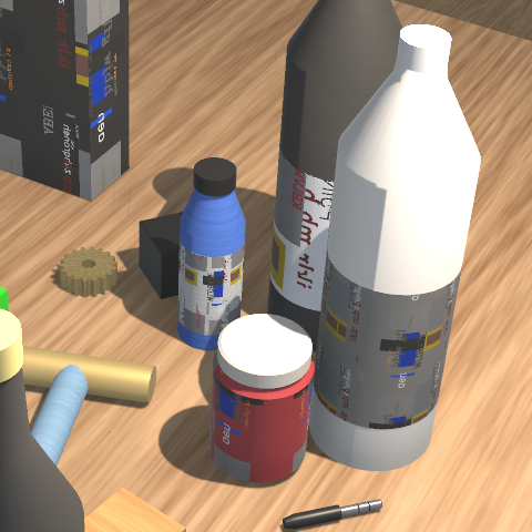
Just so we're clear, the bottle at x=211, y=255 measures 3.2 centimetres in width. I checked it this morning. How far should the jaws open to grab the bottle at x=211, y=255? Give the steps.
True span = 3.2 cm (from the question)
No estimate is needed, so the answer is 3.2 cm.
